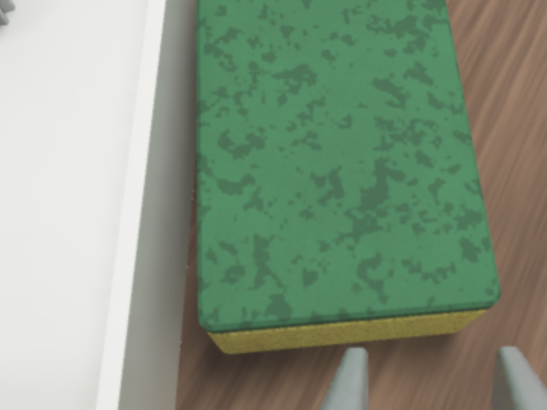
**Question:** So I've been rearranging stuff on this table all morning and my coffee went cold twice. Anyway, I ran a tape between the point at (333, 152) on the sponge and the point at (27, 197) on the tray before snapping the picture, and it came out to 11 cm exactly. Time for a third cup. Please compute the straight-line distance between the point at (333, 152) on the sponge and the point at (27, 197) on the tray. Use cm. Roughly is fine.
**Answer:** 11 cm

